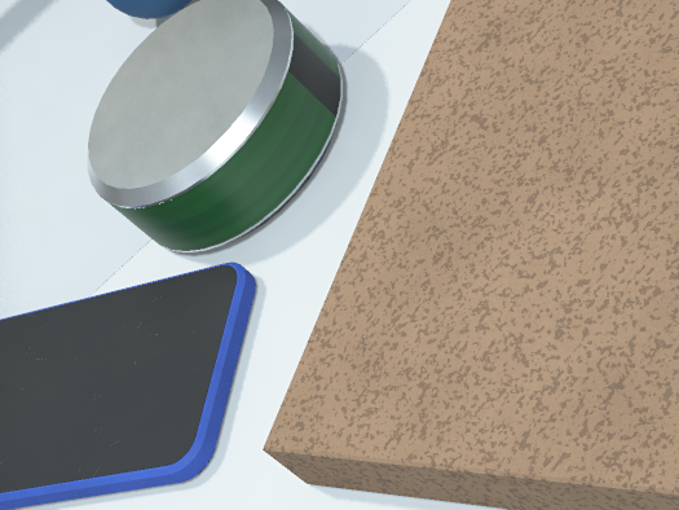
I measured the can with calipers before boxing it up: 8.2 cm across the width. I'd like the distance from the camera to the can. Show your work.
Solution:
Real size = 8.2 cm (given)
Opposite edges: (123, 214), (307, 30)
Size in the image = sqrt((307 - 123)^2 + (214 - 30)^2) = 260 px
Focal length: about 1850 px
Distance = focal length * real size / size in the image = 1850 * 8.2 / 260 = 58.3 cm
